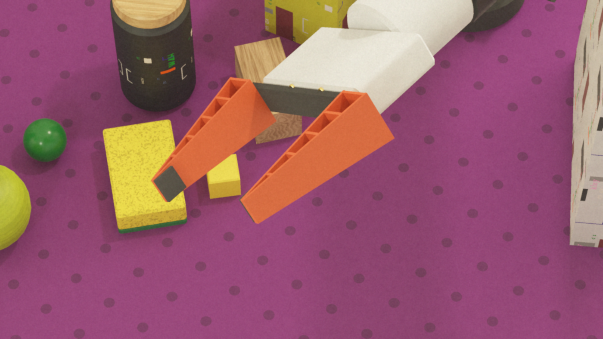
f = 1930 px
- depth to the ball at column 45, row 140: 1.59 metres
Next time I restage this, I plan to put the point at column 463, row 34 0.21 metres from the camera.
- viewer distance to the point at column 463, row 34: 1.69 metres
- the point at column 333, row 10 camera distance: 1.62 metres
